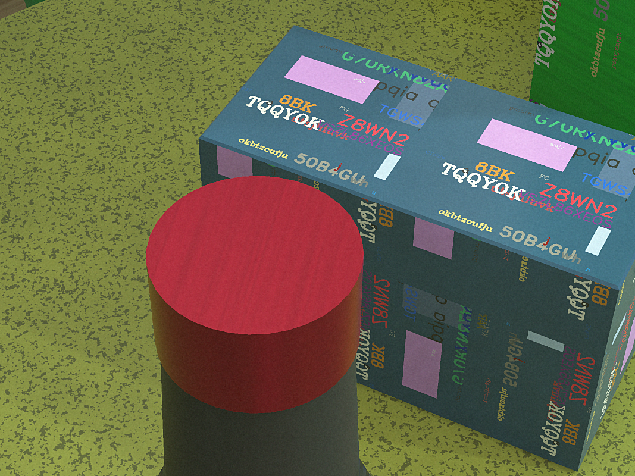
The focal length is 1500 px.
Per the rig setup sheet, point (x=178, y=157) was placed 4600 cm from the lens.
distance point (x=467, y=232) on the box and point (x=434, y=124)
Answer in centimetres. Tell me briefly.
It comes to 4.5 cm.
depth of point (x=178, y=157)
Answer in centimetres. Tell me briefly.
4600 cm can't be right. It looks like about 55.6 cm.
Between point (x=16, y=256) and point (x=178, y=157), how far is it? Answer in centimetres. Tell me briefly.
Roughly 7.4 cm.
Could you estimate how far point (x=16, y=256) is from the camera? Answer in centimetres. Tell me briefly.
Close to 52 cm.
